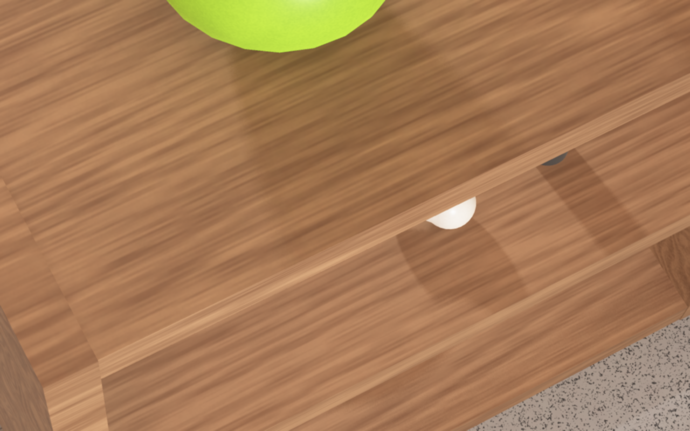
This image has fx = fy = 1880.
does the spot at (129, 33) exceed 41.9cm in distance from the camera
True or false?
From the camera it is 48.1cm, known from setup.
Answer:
True
